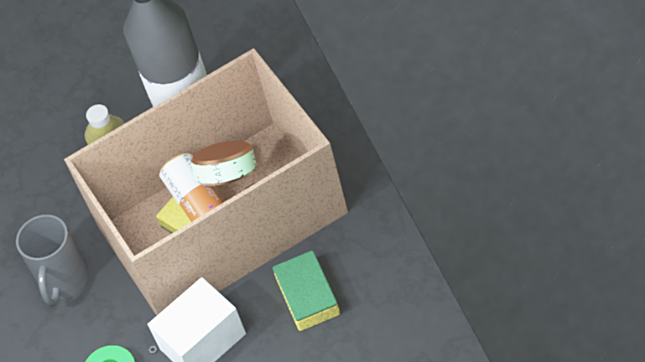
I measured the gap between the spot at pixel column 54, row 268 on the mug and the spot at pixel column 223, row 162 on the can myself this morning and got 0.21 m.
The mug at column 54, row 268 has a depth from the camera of 1.69 m.
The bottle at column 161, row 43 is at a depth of 1.68 m.
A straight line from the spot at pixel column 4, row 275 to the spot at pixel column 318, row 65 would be 0.42 m long.
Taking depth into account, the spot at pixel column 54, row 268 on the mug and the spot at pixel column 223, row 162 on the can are 0.21 m apart.
